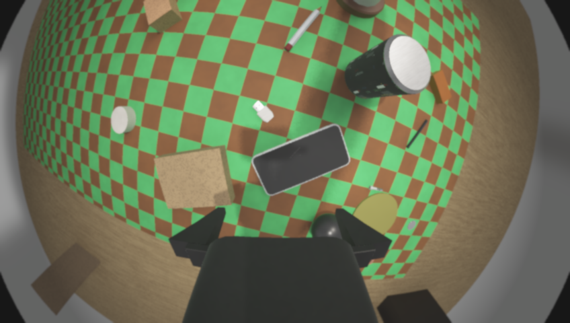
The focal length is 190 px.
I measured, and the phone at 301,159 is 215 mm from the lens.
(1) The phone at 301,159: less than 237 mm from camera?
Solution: yes
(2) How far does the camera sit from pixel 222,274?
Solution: ~53 mm
